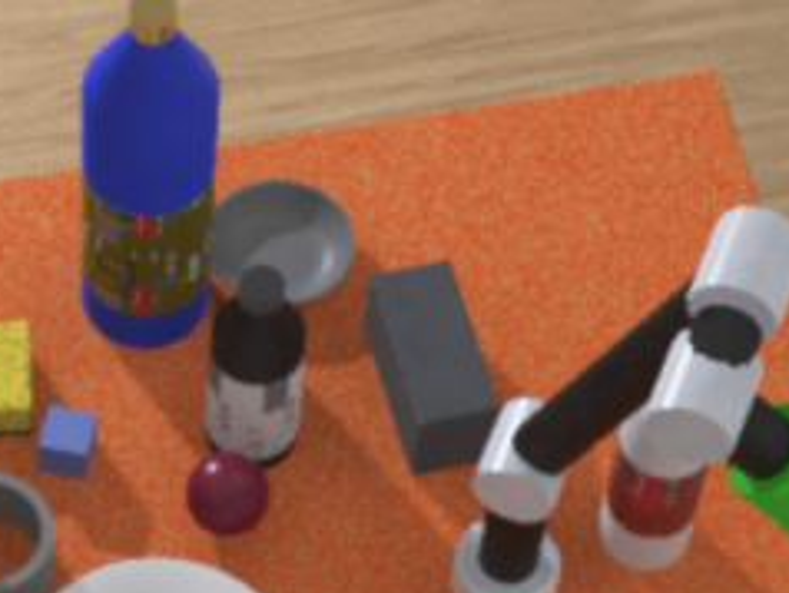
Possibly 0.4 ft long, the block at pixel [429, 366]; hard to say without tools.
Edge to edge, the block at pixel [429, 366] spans 0.2 ft.
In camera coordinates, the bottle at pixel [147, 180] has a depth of 8.2 ft.
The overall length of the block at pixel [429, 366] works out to 0.5 ft.
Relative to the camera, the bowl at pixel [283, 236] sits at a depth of 8.9 ft.
